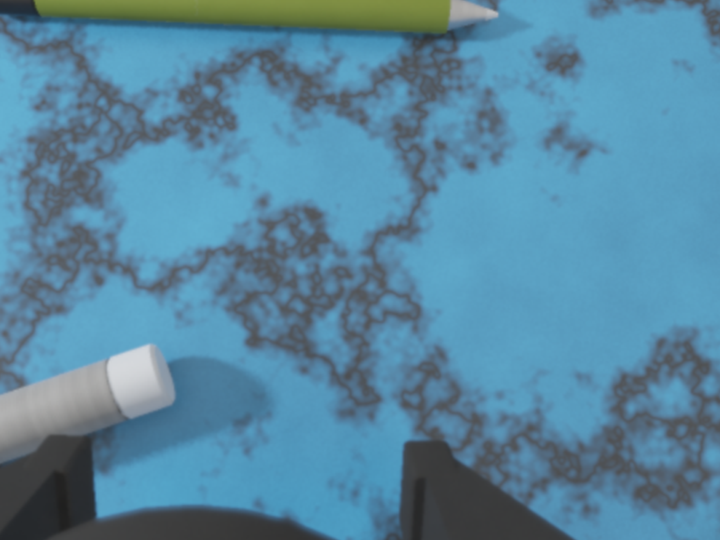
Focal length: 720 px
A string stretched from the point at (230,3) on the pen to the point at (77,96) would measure 5.1 cm.
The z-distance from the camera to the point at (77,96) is 20.3 cm.
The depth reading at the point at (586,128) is 20.9 cm.
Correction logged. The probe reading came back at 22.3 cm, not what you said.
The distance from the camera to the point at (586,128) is 22.3 cm.
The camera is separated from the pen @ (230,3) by 21.4 cm.
